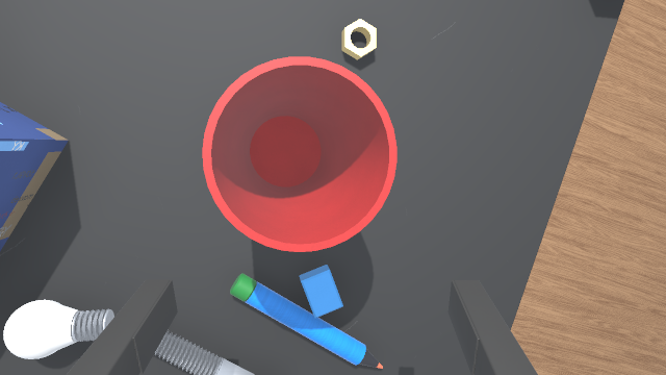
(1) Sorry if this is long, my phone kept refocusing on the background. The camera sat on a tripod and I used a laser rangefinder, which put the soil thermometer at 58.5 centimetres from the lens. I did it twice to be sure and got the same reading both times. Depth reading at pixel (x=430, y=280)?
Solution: 28.5 centimetres
